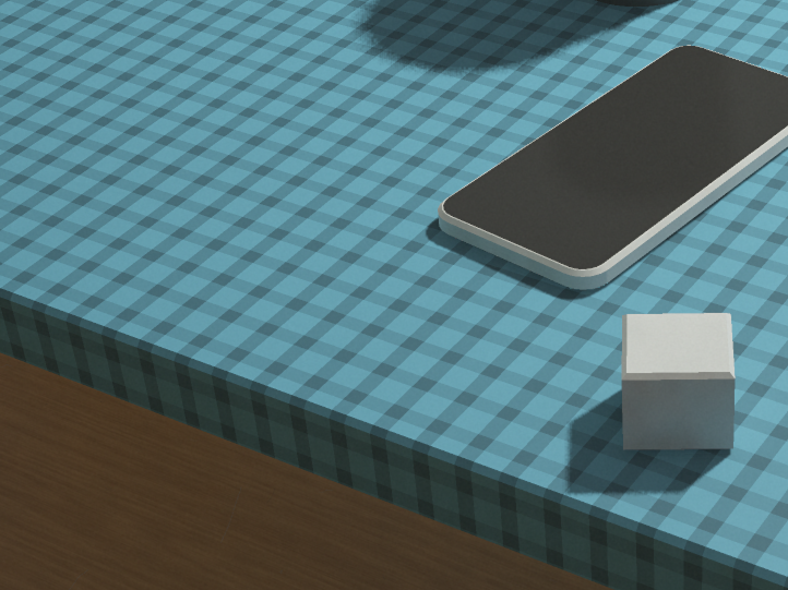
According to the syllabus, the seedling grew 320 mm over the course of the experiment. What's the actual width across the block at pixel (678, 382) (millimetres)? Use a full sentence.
The width across the block at pixel (678, 382) works out to 31mm.
